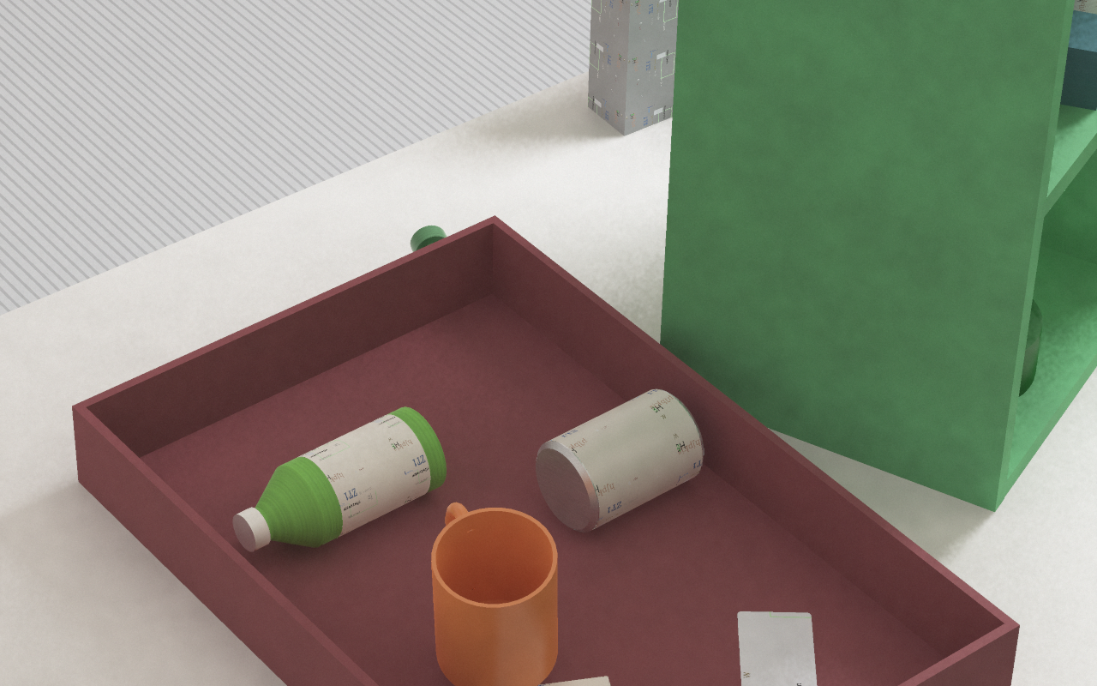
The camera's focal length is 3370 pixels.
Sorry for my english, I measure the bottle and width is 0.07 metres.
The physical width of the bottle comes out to 0.07 metres.
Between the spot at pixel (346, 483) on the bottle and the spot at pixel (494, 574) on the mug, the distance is 0.17 metres.
